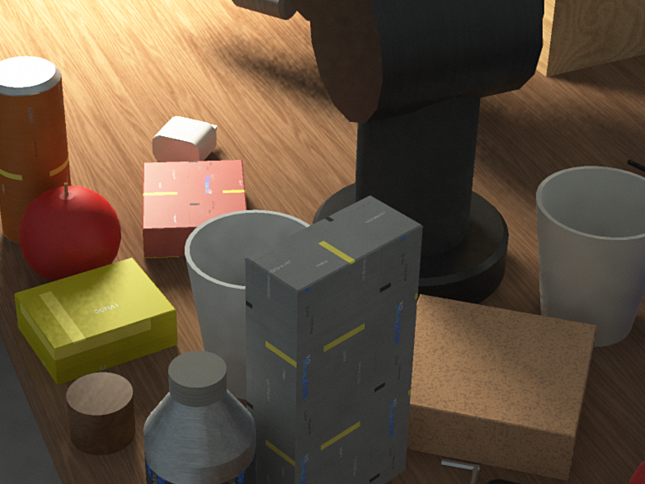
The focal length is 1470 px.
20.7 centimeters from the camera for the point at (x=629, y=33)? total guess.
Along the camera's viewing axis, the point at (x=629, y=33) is 133.9 centimeters out.
